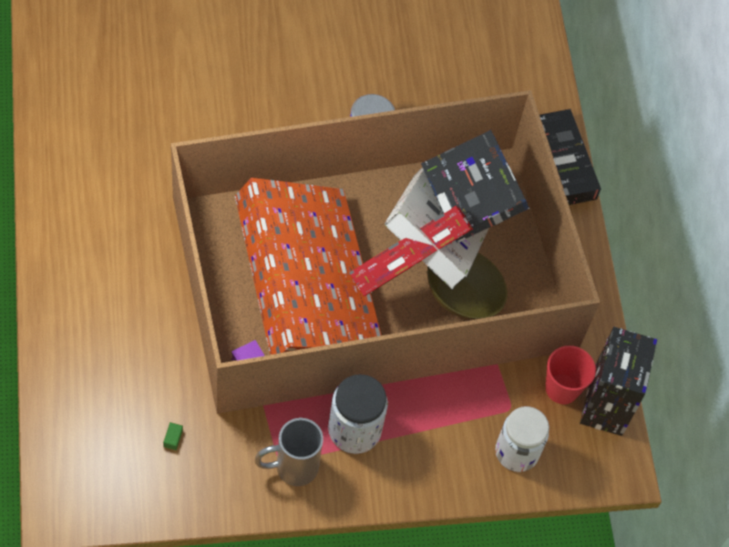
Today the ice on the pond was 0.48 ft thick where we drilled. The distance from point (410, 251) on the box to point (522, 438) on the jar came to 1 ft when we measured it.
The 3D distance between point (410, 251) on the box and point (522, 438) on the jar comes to 1 ft.
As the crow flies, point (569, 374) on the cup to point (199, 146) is 2.1 ft.
